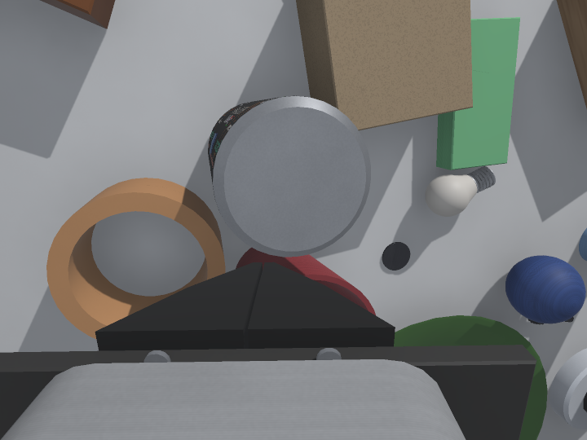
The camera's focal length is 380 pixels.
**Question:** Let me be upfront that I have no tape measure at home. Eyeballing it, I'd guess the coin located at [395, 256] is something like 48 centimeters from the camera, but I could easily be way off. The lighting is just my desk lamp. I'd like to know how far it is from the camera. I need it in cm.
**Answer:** ~31.3 centimeters

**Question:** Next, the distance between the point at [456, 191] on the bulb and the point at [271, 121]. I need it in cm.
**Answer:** ~18.4 centimeters

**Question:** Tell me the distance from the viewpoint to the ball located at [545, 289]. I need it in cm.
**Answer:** ~29.9 centimeters

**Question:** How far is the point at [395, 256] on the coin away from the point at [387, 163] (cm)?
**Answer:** ~7.7 centimeters

